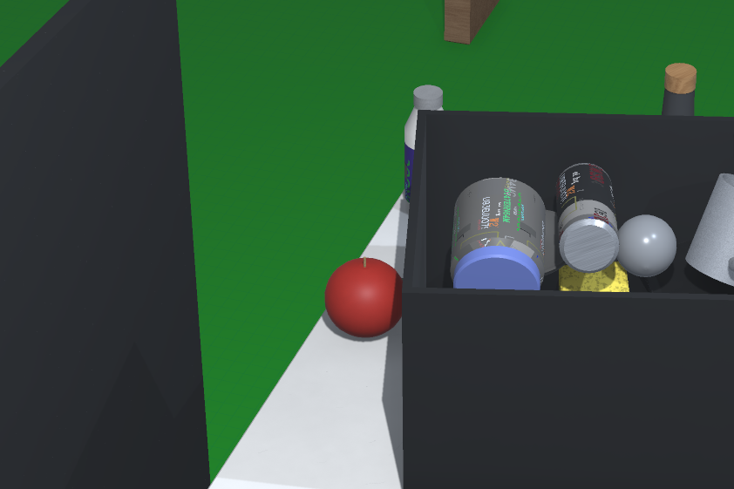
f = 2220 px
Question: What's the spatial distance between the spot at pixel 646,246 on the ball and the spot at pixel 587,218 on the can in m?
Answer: 0.08

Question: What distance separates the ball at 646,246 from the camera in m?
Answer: 2

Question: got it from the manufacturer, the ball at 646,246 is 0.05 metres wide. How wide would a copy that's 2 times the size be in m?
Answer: 0.1

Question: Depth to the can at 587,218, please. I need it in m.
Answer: 1.9

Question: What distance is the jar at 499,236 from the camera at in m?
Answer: 1.88

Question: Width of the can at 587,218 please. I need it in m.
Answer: 0.05

